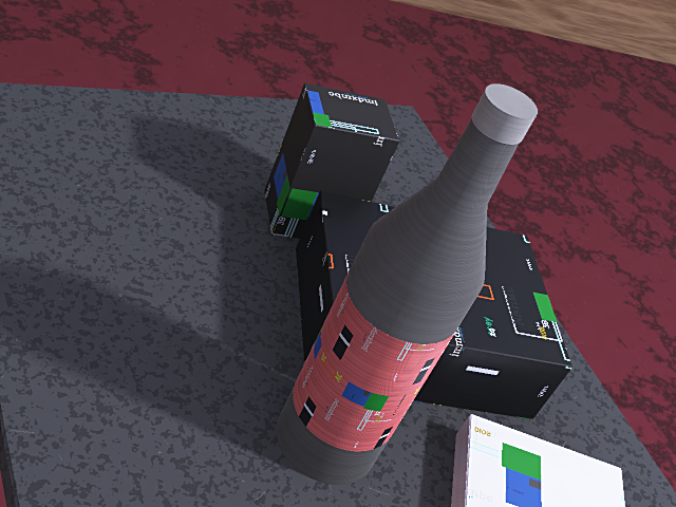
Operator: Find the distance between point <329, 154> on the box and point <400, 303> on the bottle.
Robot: 25.9 centimetres.
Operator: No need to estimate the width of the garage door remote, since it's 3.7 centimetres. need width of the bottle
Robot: 7.2 centimetres.
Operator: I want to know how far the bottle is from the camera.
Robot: 54.4 centimetres.
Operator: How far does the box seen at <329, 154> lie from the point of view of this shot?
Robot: 77.5 centimetres.
